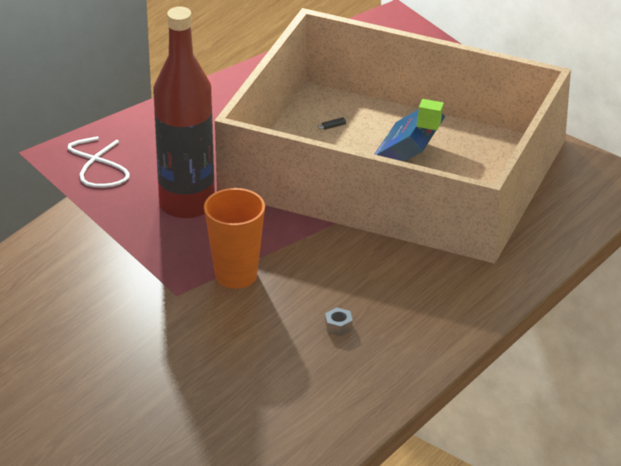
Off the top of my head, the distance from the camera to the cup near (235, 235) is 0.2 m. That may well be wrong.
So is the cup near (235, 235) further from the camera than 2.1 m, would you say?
yes
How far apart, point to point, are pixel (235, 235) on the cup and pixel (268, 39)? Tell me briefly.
roughly 2.25 m
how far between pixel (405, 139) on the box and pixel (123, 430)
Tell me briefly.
My estimate is 0.62 m.
